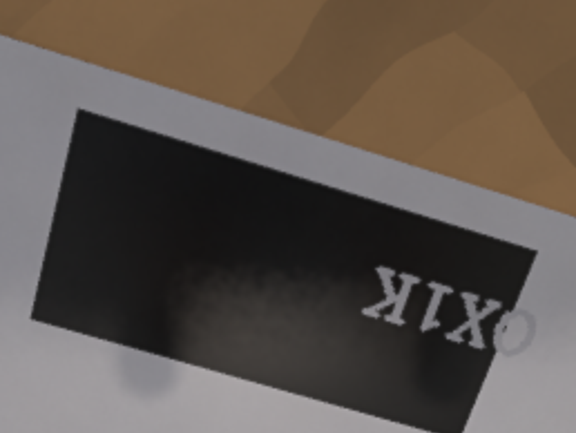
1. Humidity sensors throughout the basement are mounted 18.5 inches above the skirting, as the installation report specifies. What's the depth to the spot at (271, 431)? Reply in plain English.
The spot at (271, 431) sits 6.2 inches from the camera.
